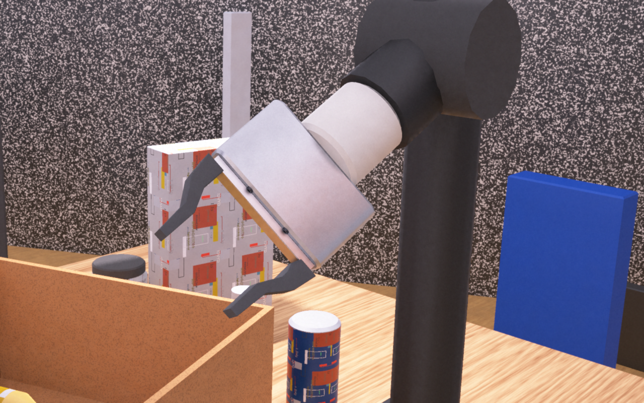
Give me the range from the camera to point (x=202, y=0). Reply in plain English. Point (x=202, y=0) sits 3.957 m from the camera.
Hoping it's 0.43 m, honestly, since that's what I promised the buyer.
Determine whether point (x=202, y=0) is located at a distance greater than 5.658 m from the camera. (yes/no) No
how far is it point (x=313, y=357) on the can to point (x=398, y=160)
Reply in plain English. In the real scene, point (x=313, y=357) on the can and point (x=398, y=160) are separated by 2.89 m, point to point.
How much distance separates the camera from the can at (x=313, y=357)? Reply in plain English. Relative to the camera, the can at (x=313, y=357) sits at a depth of 1.102 m.
